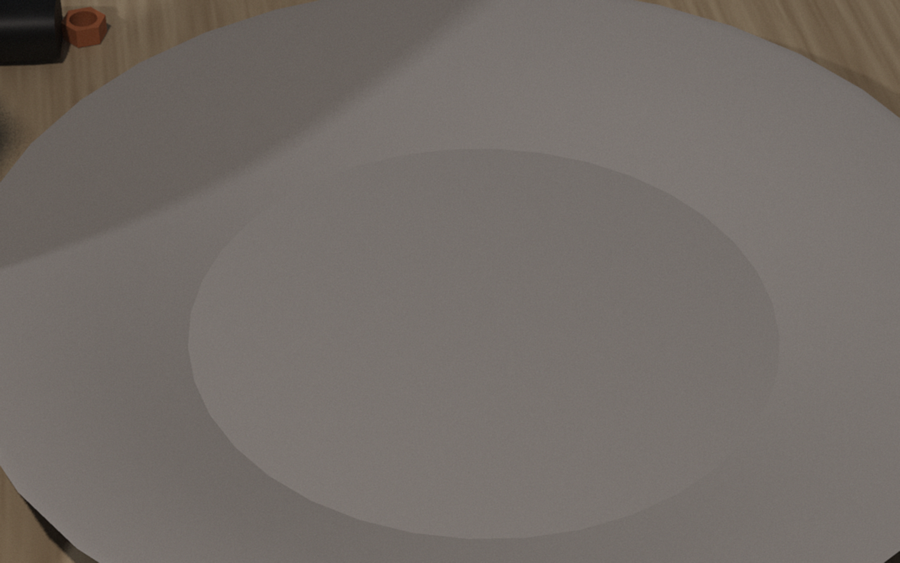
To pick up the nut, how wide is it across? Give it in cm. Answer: 1.1cm
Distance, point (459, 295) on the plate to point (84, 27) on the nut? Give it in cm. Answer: 13.6cm
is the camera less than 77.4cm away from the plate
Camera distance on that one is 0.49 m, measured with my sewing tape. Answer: Yes
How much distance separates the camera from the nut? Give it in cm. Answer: 56.6cm
